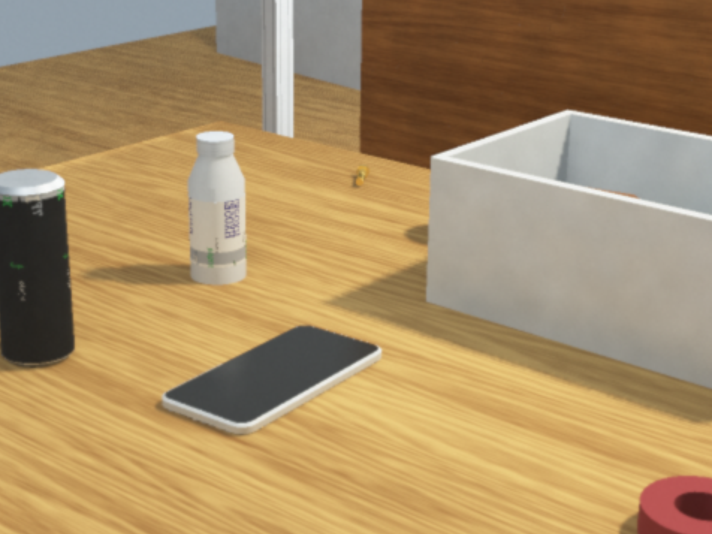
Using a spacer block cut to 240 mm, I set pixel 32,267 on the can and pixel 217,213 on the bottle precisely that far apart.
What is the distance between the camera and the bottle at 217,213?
approximately 1293 mm

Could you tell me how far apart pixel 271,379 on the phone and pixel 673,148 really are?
approximately 486 mm

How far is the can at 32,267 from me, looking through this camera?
approximately 1098 mm

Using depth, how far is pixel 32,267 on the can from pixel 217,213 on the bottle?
240 mm

